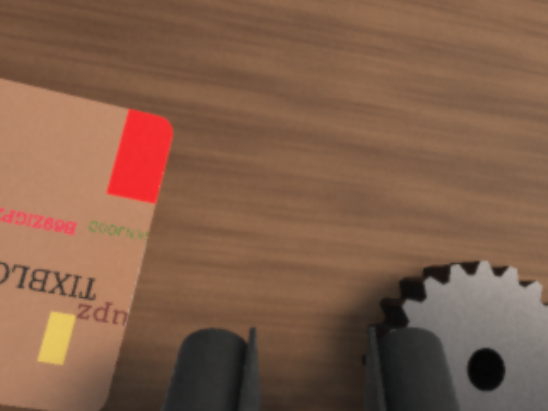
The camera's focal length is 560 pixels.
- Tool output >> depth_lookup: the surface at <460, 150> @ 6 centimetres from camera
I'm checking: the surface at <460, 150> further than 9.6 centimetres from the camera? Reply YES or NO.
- NO
